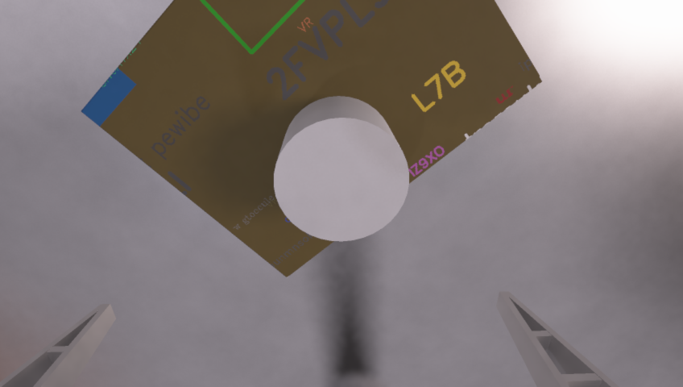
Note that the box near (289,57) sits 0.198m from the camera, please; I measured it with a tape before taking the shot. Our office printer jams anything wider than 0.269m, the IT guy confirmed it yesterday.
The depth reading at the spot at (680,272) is 0.389m.
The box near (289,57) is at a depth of 0.198m.
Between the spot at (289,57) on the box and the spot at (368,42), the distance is 0.043m.
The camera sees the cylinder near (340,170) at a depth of 0.177m.
